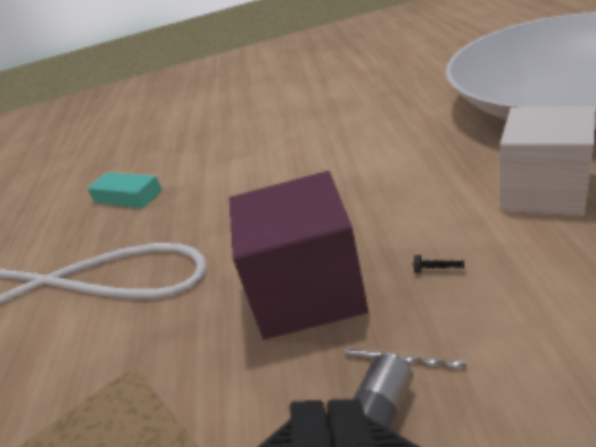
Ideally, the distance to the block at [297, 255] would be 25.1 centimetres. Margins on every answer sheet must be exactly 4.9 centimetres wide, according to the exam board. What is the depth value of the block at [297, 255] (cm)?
23.8 centimetres

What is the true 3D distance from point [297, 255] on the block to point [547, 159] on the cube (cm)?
14.4 centimetres

